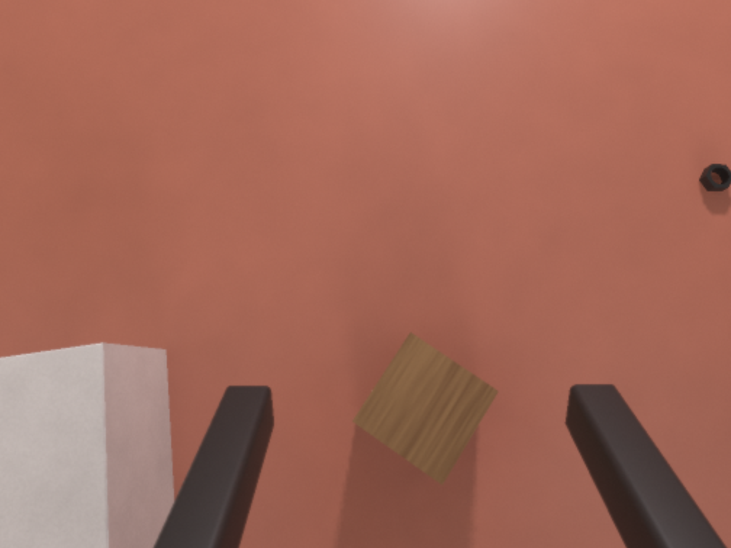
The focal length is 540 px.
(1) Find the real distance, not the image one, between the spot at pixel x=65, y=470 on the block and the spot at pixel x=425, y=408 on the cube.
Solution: 10 cm.
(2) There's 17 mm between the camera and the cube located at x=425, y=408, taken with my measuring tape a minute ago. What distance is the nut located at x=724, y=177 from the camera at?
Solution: 21 cm.
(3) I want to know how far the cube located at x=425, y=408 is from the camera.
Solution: About 17 cm, going by the photo. Is 17 mm a typo?
